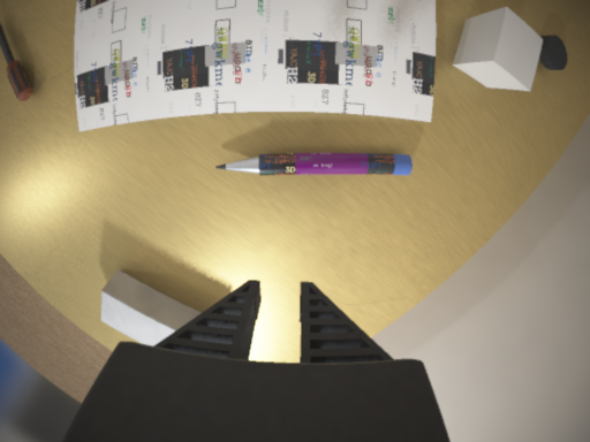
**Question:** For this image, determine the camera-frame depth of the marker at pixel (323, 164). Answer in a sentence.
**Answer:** The range from the camera to the marker at pixel (323, 164) is 16.7 centimetres.

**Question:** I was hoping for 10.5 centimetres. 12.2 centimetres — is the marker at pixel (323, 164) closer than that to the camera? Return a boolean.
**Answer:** false

